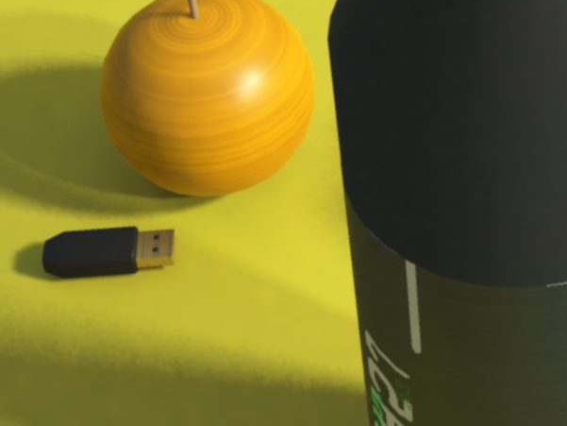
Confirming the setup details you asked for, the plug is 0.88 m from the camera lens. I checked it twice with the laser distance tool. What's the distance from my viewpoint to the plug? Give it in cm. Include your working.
Depth = 88.0 cm (your figure)
There's nothing to calculate: the depth is 88.0 cm.
